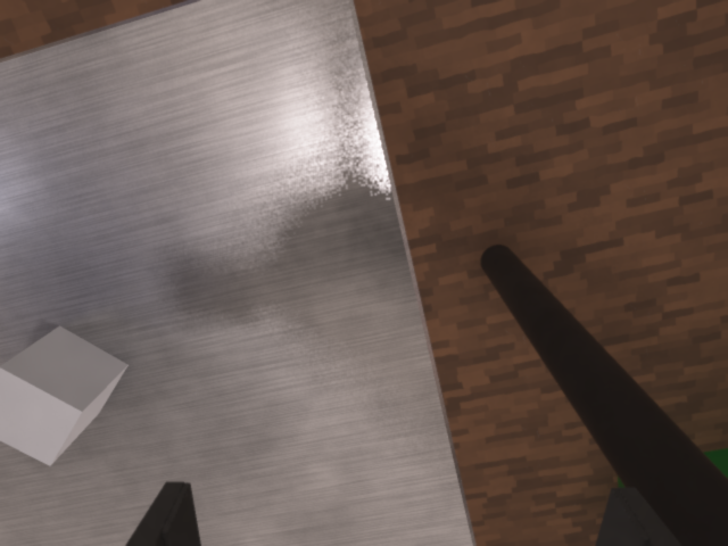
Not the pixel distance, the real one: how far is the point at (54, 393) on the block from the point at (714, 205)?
1405 millimetres
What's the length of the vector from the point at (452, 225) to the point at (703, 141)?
630 millimetres
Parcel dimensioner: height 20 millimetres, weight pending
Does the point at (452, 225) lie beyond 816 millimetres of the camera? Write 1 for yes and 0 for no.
1
